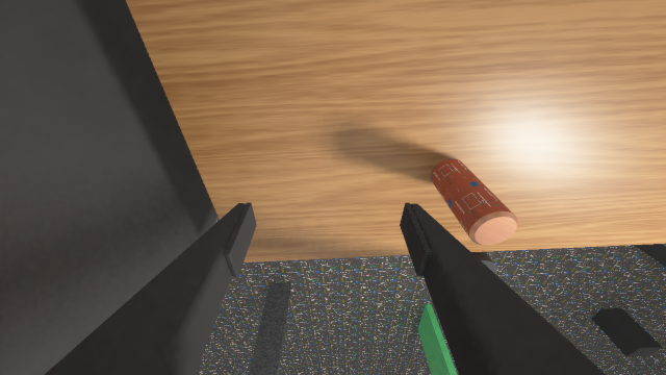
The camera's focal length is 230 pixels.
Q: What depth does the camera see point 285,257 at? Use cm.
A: 48.9 cm.
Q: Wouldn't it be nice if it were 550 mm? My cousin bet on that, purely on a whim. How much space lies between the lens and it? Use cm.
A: 48.9 cm.
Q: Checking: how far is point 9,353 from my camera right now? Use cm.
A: 23.2 cm.
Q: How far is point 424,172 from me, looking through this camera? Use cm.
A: 37.8 cm.
